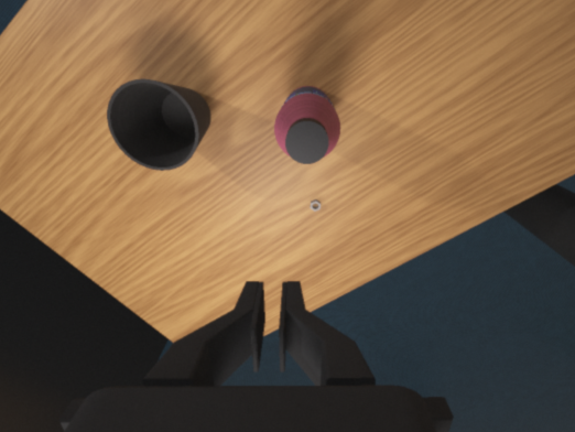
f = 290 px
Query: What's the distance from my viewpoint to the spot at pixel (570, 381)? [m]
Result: The camera is 1.928 meters from the spot at pixel (570, 381).
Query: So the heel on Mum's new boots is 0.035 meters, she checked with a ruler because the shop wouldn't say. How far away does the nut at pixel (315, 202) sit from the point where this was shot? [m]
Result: It's roughly 0.366 meters from the lens.
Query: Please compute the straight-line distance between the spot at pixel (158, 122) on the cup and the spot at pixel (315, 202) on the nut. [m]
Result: 0.203 meters or so.
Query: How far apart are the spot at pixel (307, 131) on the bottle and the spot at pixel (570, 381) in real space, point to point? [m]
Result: Straight line: 2.826 meters.
